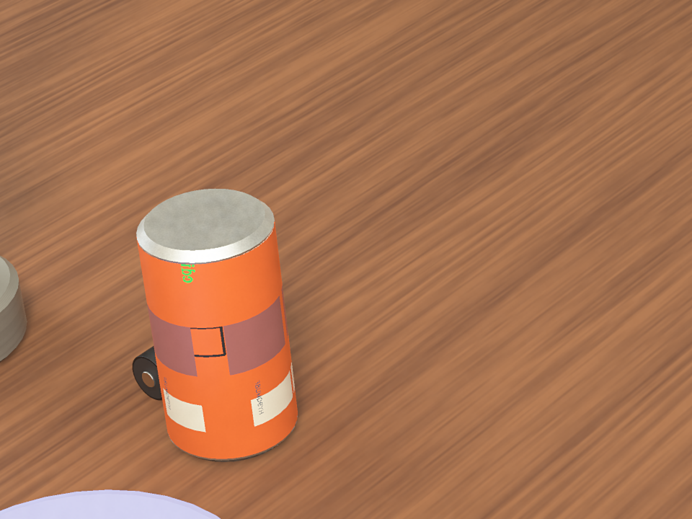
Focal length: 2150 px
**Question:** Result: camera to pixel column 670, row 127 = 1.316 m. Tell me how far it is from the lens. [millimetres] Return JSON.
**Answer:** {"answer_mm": 1316}

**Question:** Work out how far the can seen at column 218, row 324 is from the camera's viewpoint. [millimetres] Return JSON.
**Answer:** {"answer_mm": 1015}

